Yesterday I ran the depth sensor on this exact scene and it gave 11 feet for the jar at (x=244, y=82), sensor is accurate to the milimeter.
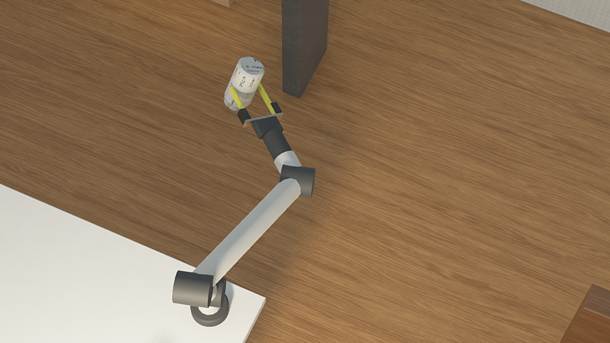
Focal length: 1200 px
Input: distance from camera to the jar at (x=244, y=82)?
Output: 11 feet.
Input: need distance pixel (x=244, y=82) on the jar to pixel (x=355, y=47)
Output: About 5 feet.
